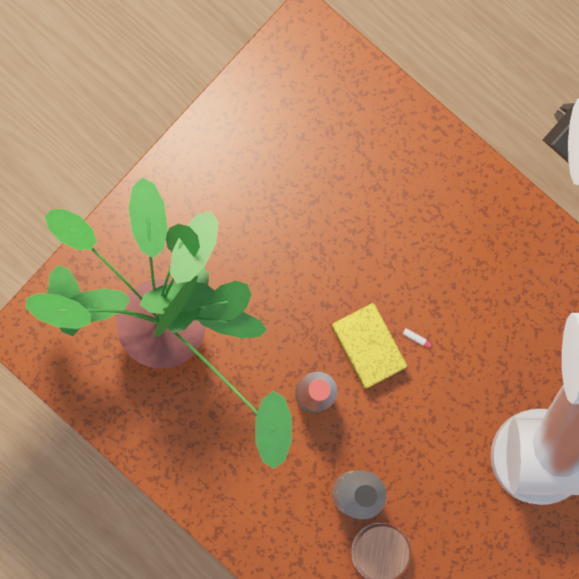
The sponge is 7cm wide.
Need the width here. 7cm
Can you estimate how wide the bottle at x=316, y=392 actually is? 6cm
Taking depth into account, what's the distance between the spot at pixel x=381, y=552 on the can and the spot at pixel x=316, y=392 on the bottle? 27cm
